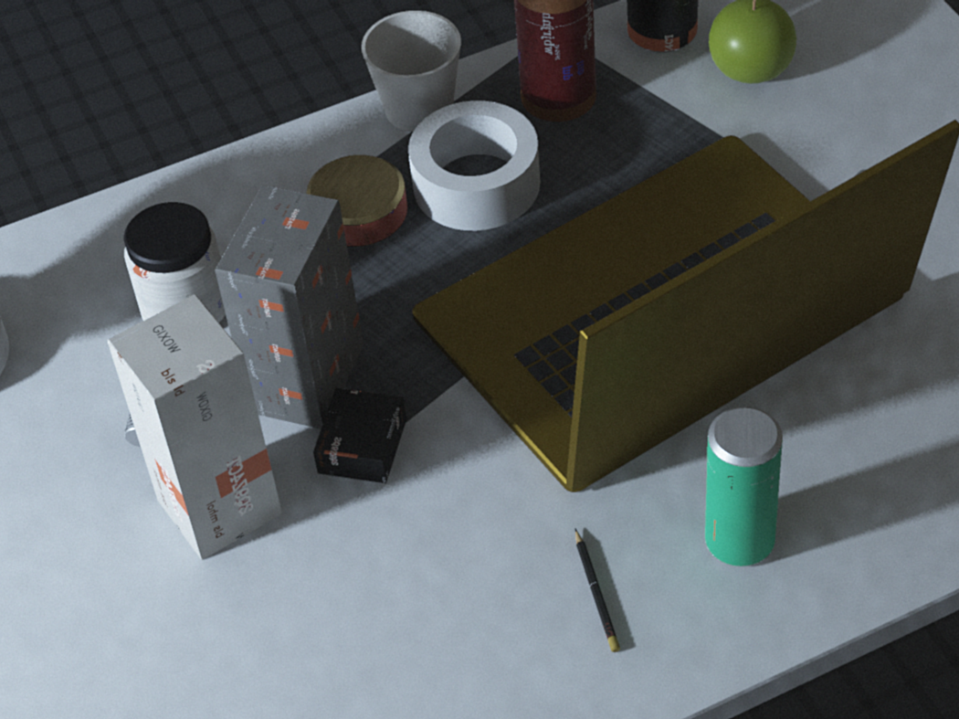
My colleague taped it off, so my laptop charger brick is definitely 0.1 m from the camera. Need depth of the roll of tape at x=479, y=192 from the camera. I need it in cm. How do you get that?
Real span ≈ 10.9 cm
Edge pixels: (411, 171), (538, 159)
Span in the image = √((538 - 411)² + (171 - 159)²) = 128 px
Focal length ≈ 2070 px
Depth = focal length × real span / span in the image = 2070 × 10.9 / 128 = 176.3 cm
